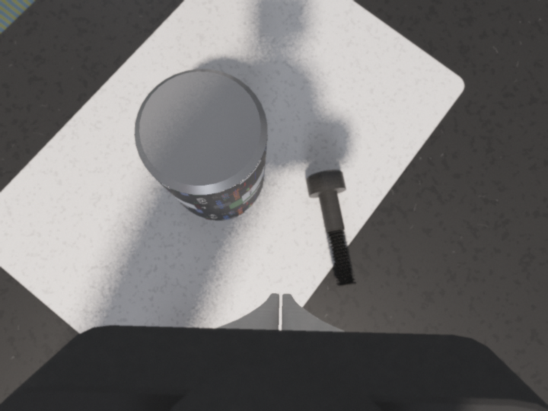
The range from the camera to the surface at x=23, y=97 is 33 centimetres.
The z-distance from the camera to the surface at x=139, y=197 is 32 centimetres.
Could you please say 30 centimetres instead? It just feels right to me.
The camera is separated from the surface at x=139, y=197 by 32 centimetres.
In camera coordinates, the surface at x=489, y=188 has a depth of 33 centimetres.
